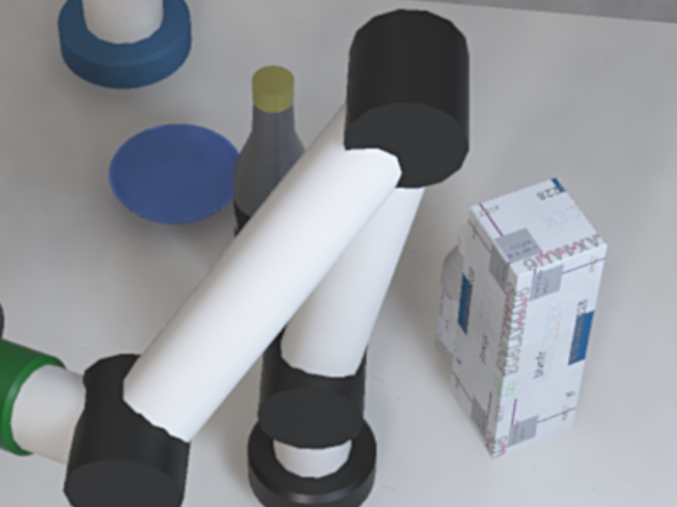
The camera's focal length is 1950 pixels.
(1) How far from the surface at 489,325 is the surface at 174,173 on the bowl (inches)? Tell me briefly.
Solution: Straight line: 14.6 in.
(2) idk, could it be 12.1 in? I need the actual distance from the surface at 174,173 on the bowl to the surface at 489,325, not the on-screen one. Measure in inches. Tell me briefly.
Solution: Looks like 14.6 in.
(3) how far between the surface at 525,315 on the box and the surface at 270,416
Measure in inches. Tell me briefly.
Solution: I get 7.3 in.
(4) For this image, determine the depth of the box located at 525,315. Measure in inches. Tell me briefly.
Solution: 51.8 in from the camera.
